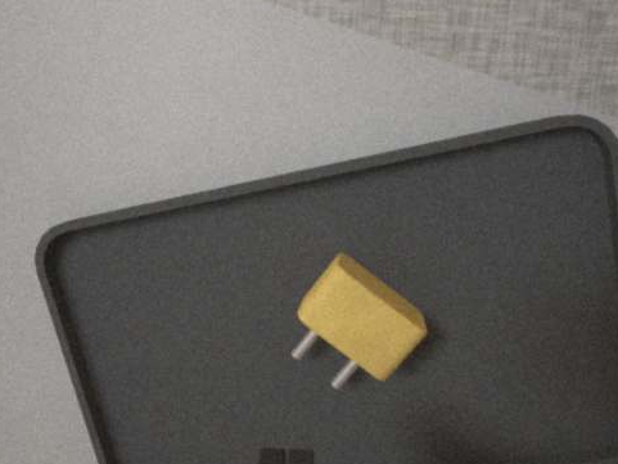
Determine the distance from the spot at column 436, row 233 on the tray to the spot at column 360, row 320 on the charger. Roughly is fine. 5 cm
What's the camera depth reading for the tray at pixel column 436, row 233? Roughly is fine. 19 cm
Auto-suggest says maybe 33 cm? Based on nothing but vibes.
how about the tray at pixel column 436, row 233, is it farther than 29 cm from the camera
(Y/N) N
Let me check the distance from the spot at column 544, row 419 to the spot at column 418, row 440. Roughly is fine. 5 cm
